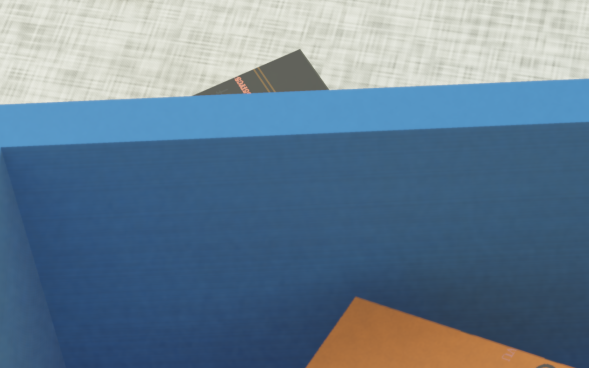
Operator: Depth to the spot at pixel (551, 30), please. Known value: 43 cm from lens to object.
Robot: 43 cm, going by the figure you gave.
